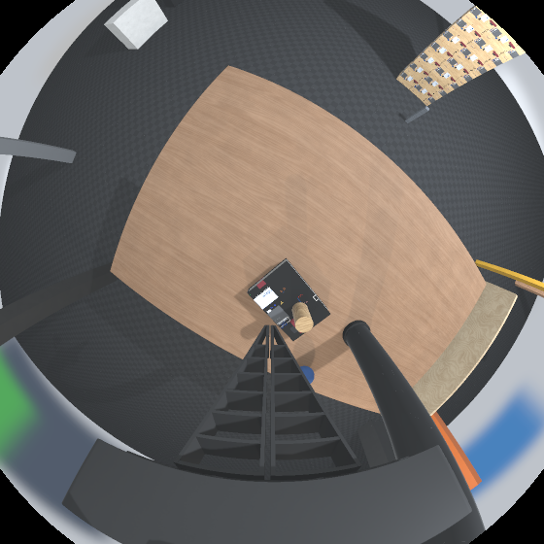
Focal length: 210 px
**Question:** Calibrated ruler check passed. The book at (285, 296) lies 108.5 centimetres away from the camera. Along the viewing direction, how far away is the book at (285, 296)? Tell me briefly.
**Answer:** The z-distance from the camera to the book at (285, 296) is 108.5 centimetres.

